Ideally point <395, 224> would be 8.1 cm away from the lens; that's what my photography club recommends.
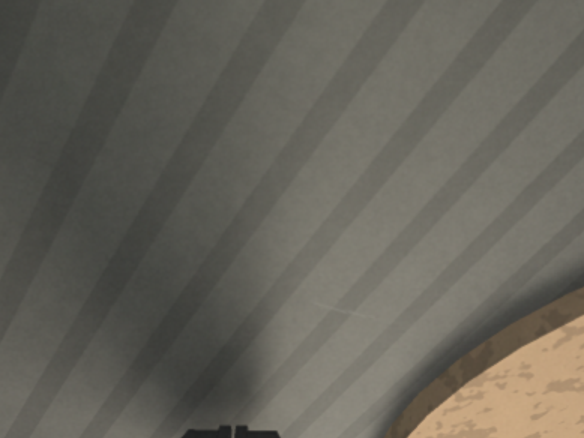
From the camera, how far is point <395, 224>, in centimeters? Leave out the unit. 7.6
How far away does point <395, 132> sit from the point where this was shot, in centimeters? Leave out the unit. 6.7
